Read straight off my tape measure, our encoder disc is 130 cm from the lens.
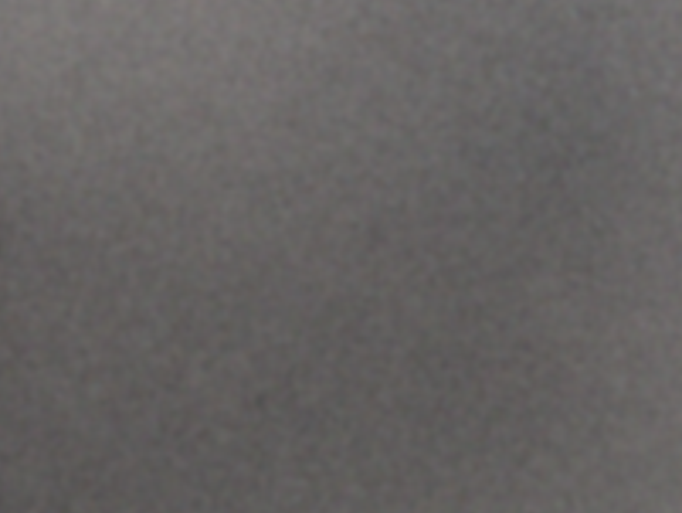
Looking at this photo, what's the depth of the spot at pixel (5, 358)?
Estimated at 14.1 cm.
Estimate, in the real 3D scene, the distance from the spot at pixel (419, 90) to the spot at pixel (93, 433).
My estimate is 4.8 cm.
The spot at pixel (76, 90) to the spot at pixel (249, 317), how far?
They're about 2.7 cm apart.
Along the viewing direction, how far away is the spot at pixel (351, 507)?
Depth: 13.7 cm.
